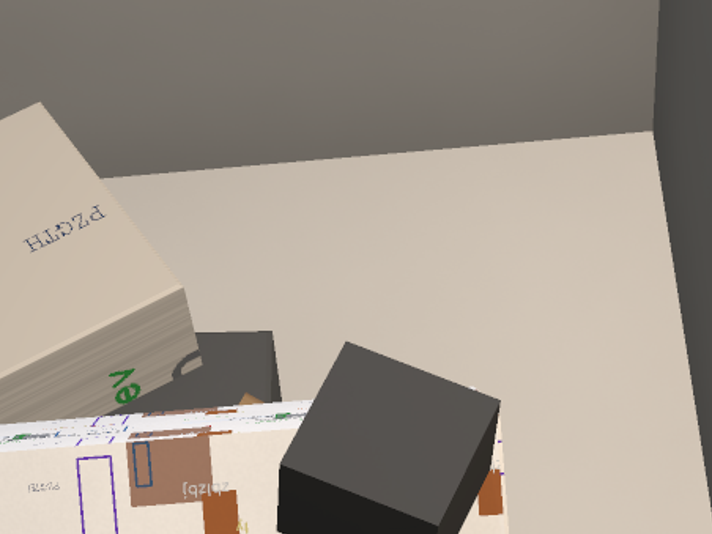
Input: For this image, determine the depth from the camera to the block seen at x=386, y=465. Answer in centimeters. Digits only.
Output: 53.3
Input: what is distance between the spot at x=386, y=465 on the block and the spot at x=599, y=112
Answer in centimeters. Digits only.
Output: 26.2
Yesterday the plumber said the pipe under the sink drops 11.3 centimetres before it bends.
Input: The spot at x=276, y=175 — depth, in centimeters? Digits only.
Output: 78.4
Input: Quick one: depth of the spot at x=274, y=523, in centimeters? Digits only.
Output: 56
